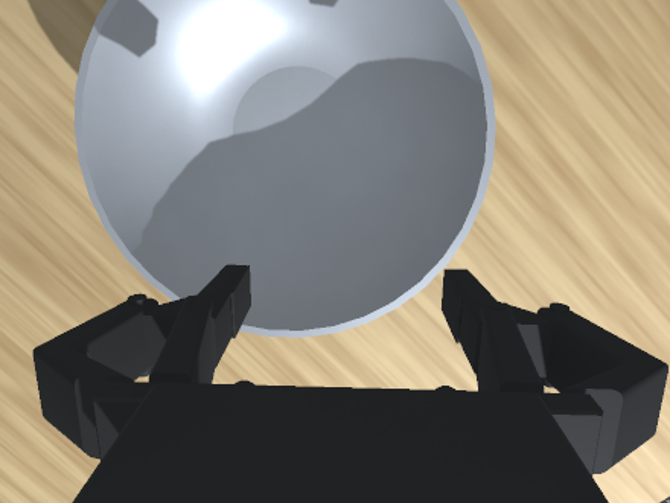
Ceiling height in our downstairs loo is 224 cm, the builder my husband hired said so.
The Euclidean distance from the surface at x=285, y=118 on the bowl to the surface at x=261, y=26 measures 4 cm.
